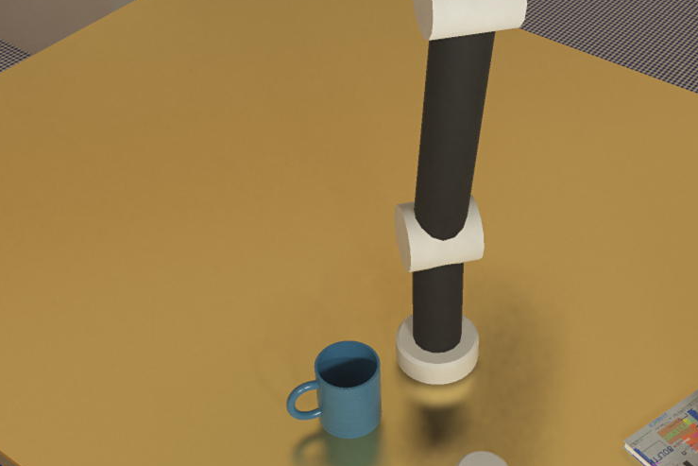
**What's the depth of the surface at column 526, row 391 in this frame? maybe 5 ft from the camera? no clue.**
4.4 ft.

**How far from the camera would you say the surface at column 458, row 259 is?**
4.1 ft.

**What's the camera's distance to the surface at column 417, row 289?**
4.2 ft.

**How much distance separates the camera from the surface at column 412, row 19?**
6.5 ft.

